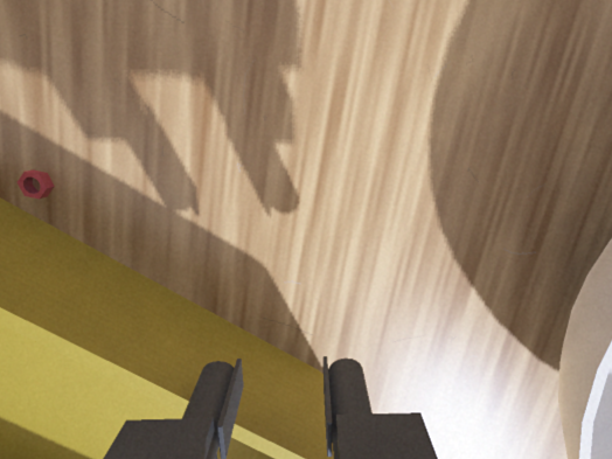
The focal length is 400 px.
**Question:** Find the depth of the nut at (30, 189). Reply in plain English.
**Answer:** The depth of the nut at (30, 189) is 15.9 centimeters.

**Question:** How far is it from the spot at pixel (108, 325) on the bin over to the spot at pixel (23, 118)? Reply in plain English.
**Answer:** Going straight from the spot at pixel (108, 325) on the bin to the spot at pixel (23, 118) covers 8.6 centimeters.

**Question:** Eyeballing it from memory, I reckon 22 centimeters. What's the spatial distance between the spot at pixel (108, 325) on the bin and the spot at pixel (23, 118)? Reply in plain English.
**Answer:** A string stretched from the spot at pixel (108, 325) on the bin to the spot at pixel (23, 118) would measure 8.6 centimeters.

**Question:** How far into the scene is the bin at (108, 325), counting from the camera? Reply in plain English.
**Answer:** Along the camera's viewing axis, the bin at (108, 325) is 13.3 centimeters out.

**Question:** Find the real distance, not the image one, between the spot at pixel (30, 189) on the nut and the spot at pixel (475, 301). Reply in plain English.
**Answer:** The vector from the spot at pixel (30, 189) on the nut to the spot at pixel (475, 301) has a length of 18.6 centimeters.

